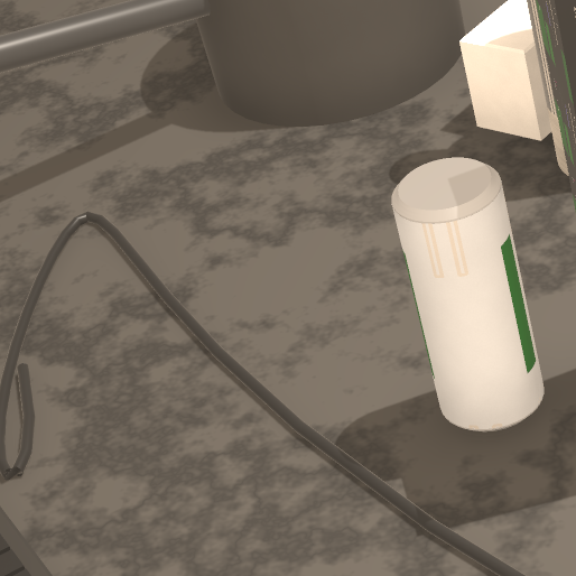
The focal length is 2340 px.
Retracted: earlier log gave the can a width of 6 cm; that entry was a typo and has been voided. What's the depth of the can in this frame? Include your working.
Physical span ~ 5.2 cm
Edges: (416, 306), (521, 283)
Span in the image = sqrt((521 - 416)**2 + (306 - 283)**2) = 107 px
Distance from the camera = focal length * physical span / span in the image = 2340 * 5.2 / 107 = 113.7 cm
